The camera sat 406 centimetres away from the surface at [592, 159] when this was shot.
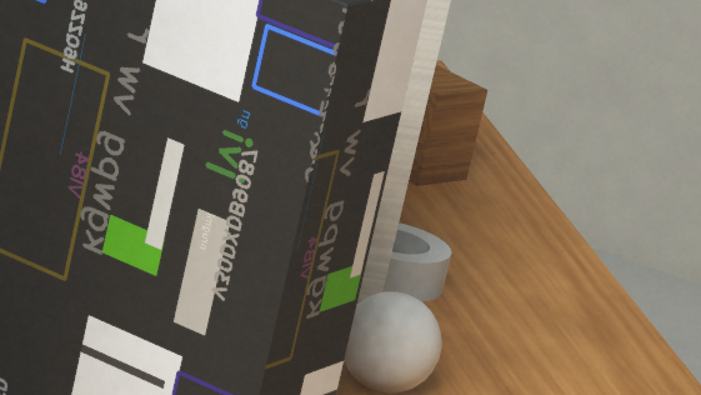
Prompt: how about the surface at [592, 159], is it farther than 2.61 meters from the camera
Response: Yep.

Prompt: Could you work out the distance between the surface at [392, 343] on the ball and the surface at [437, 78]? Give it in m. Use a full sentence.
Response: The distance from the surface at [392, 343] on the ball to the surface at [437, 78] is 0.27 meters.

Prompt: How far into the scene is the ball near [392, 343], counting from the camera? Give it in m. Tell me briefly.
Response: The depth of the ball near [392, 343] is 1.55 meters.

